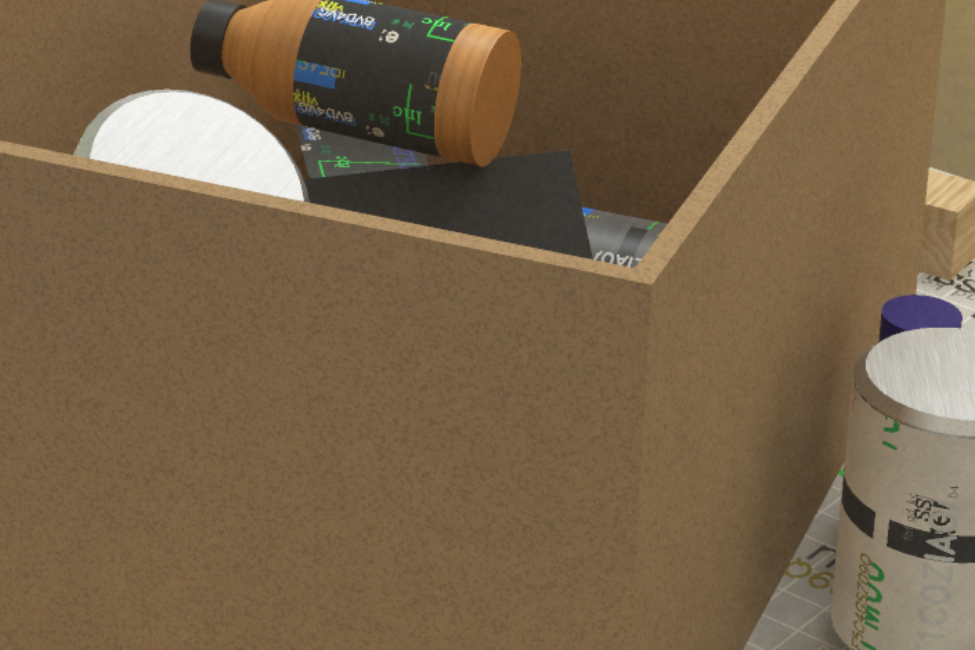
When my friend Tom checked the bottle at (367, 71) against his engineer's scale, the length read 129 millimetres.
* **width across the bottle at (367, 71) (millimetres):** 52
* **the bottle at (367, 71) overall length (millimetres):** 129
